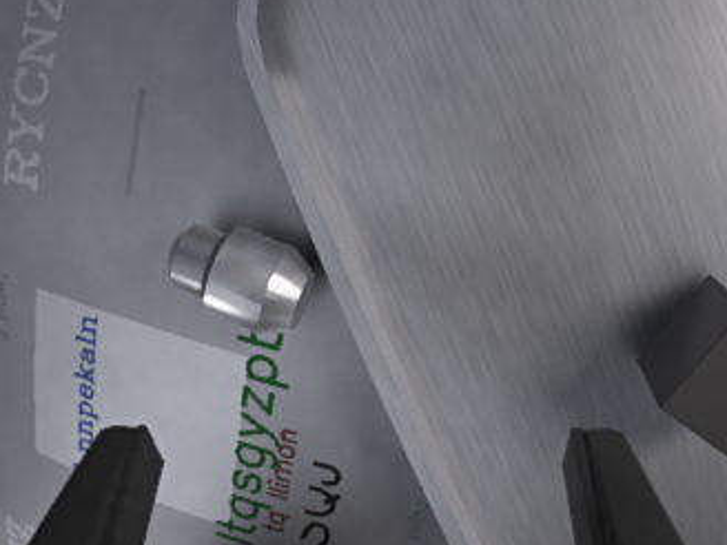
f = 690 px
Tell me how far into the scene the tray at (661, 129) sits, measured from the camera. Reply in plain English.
In camera coordinates, the tray at (661, 129) has a depth of 15.6 centimetres.
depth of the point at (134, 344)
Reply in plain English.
The point at (134, 344) sits 20.3 centimetres from the camera.
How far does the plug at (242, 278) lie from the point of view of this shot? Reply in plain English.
The camera sees the plug at (242, 278) at a depth of 16.4 centimetres.
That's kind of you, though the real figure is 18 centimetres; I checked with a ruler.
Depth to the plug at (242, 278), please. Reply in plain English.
The z-distance from the camera to the plug at (242, 278) is 18 centimetres.
